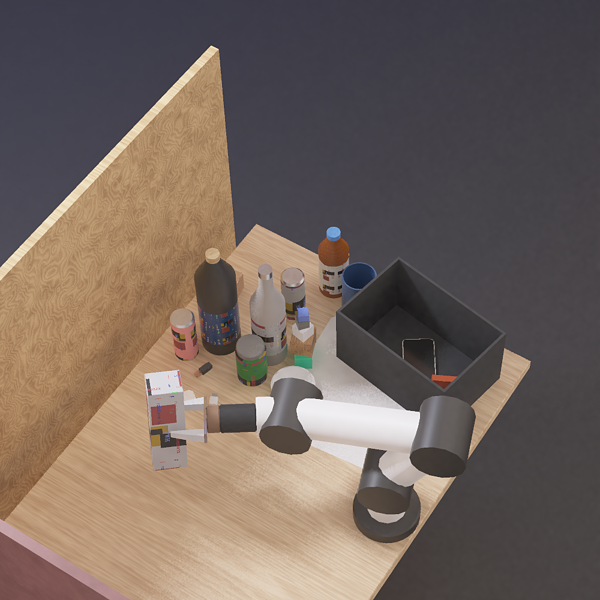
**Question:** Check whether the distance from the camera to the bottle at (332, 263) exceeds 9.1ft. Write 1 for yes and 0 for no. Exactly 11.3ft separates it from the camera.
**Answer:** 1

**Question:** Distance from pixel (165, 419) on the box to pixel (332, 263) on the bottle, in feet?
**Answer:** approx. 1.9ft

